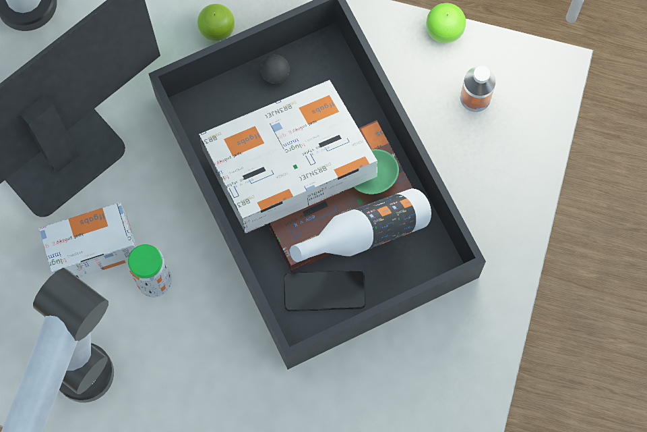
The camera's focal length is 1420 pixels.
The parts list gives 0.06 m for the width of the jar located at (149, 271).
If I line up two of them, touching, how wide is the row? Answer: 0.12 m
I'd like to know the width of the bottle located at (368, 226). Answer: About 0.07 m
